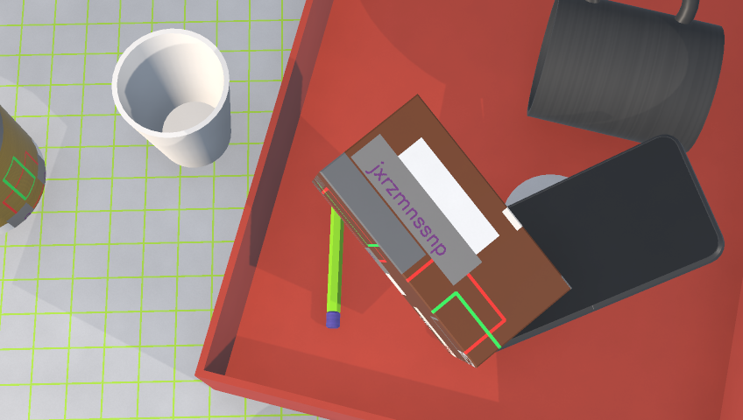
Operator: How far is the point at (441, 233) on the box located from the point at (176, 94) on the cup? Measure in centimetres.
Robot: about 22.5 cm
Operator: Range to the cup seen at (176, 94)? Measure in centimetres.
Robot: about 65.9 cm
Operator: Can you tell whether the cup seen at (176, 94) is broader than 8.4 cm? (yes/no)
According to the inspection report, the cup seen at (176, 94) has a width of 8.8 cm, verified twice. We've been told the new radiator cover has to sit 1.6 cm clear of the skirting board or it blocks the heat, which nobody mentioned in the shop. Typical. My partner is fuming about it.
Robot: yes
